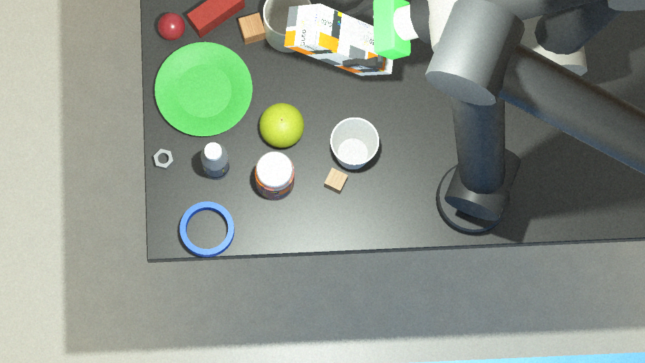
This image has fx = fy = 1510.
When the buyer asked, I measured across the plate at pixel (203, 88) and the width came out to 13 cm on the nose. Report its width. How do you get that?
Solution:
Actual size ≈ 13.0 cm (your figure)
No estimate is needed, so the answer is 13.0 cm.
